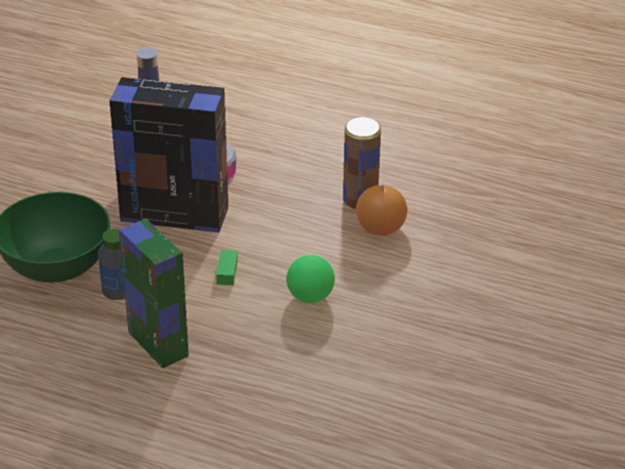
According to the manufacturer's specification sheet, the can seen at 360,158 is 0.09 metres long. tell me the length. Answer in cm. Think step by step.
True size ≈ 9.0 cm (from the question)
No estimate is needed, so the answer is 9.0 cm.
